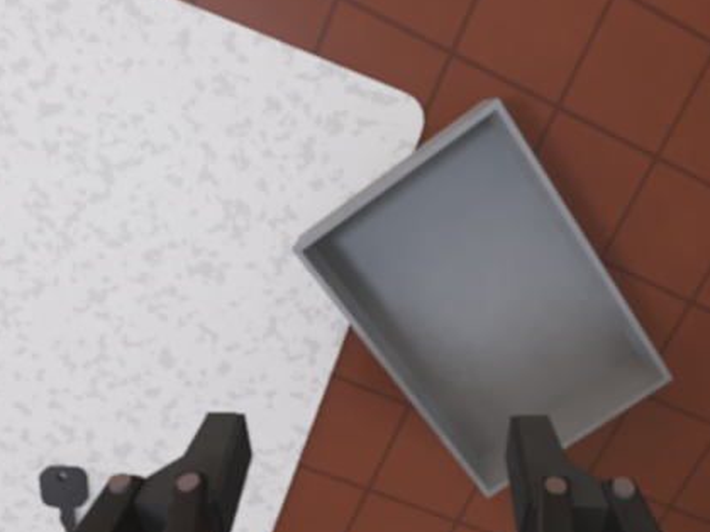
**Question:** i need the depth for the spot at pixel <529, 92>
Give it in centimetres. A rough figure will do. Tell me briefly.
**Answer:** 24 centimeters, roughly.

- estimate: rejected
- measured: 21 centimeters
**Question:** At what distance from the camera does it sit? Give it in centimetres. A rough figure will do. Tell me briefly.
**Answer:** No need to estimate: it's 21 centimeters.

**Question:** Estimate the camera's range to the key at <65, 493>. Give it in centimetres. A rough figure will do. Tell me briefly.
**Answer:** Depth: 24 centimeters.

